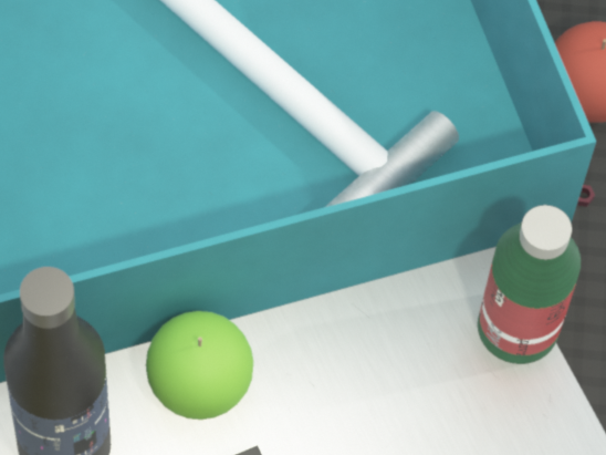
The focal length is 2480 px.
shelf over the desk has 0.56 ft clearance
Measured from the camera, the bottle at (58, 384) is 5 ft away.
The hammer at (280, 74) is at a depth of 6 ft.
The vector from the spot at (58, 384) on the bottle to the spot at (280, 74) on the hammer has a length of 1 ft.
